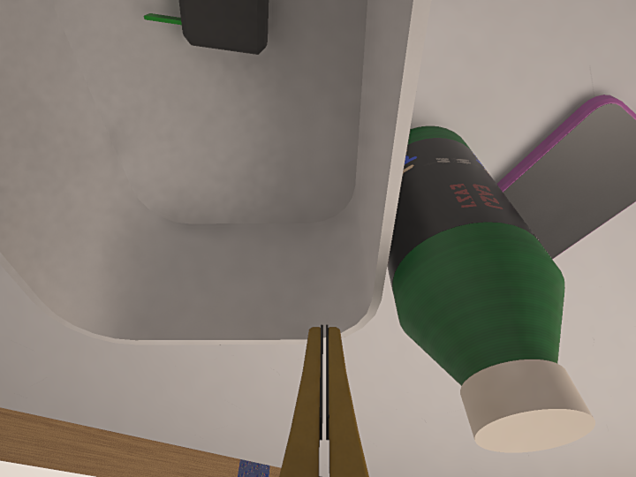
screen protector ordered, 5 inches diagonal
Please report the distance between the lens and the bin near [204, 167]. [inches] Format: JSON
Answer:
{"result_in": 8}
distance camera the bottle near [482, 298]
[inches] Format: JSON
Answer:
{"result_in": 4}
